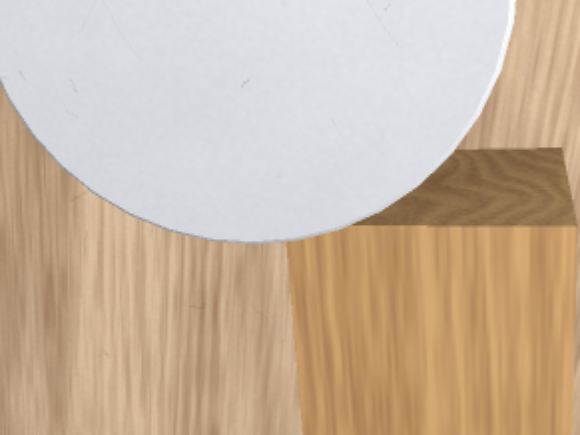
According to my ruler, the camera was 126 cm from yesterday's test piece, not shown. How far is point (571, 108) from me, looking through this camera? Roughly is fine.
Roughly 18 cm.
